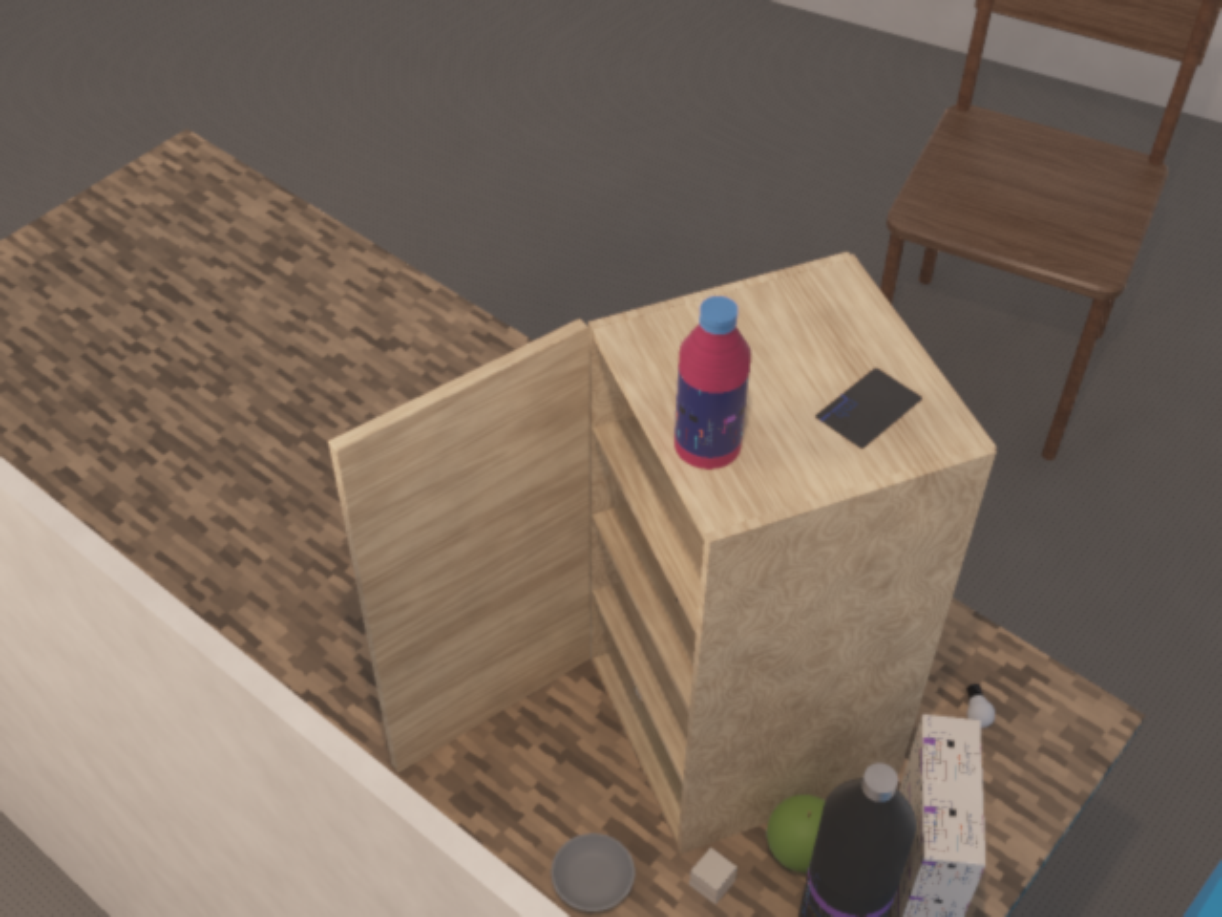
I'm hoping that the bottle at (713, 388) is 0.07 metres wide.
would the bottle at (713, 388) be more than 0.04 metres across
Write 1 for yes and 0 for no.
1
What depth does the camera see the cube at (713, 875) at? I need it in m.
1.61 metres.
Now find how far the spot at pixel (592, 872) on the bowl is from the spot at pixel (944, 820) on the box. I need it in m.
0.39 metres.
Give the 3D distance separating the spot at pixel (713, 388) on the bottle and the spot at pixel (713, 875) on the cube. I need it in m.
0.63 metres.
